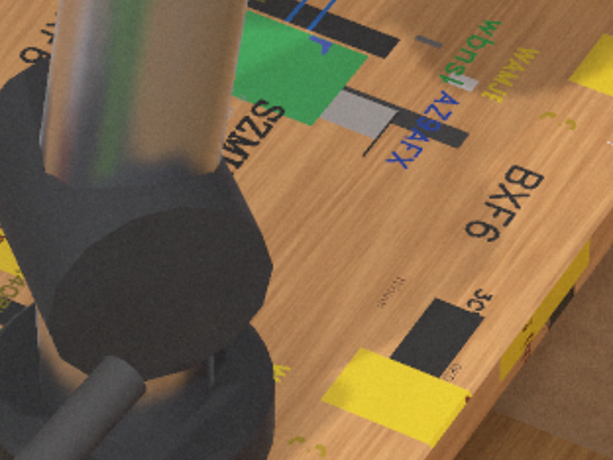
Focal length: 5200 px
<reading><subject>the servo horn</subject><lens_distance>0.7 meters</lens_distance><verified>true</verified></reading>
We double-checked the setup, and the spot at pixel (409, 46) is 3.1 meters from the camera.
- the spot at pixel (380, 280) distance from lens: 2.96 meters
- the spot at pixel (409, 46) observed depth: 3.1 meters
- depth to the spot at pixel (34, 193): 2.71 meters
